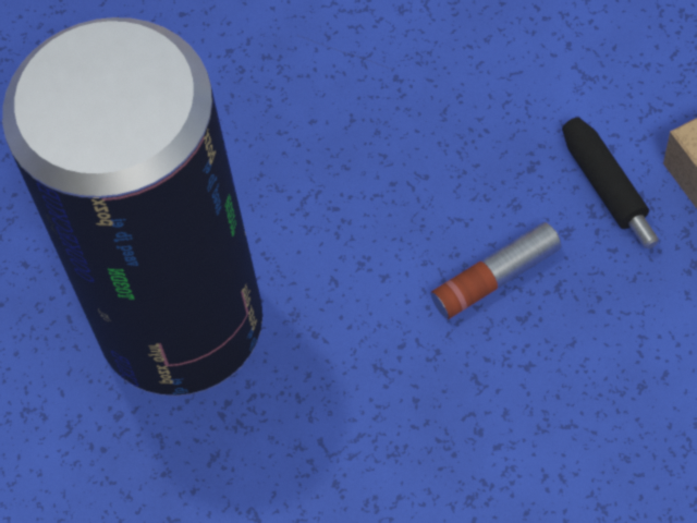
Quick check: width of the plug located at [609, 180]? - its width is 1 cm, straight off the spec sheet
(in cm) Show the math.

Physical size ~ 1.0 cm, as given
So the width is 1.0 cm.
